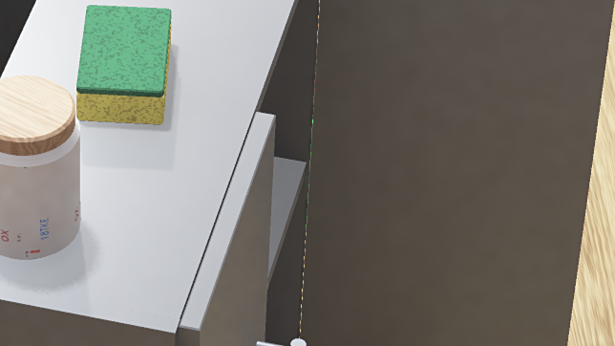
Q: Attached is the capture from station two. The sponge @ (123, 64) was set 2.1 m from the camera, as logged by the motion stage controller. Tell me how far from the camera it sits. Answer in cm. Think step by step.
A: Distance from the camera ≈ 210.0 cm (from the question)
There's nothing to calculate: the depth is 210.0 cm.
